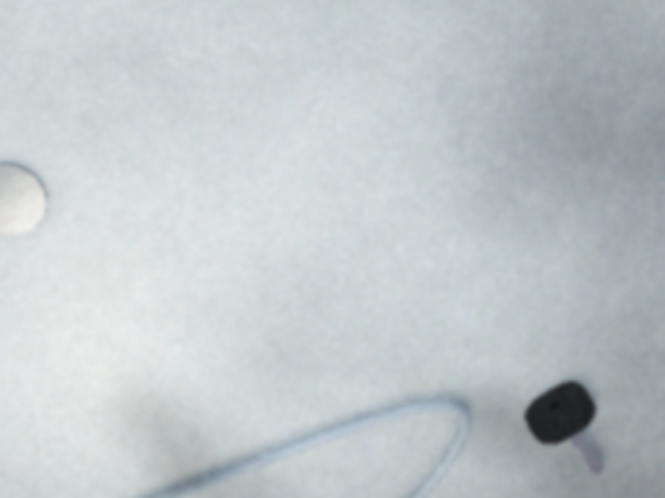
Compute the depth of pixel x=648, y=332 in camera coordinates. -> about 27.1cm
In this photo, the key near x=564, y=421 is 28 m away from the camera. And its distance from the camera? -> I think there's been a mix-up: it looks like 28.2cm, not 28 m.
